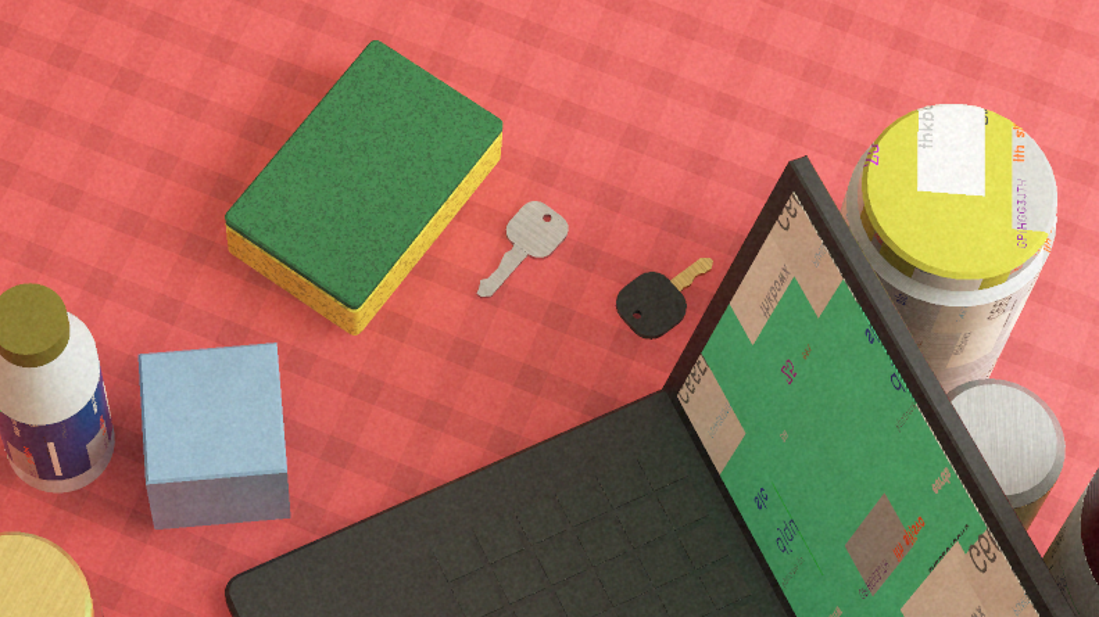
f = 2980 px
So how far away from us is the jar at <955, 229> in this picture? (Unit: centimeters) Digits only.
114.5

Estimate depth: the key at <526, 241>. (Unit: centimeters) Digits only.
130.4

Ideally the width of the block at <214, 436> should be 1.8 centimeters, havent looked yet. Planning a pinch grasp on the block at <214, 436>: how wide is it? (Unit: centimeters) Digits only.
5.6

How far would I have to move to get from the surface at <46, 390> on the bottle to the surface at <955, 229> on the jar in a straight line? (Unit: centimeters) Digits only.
35.8

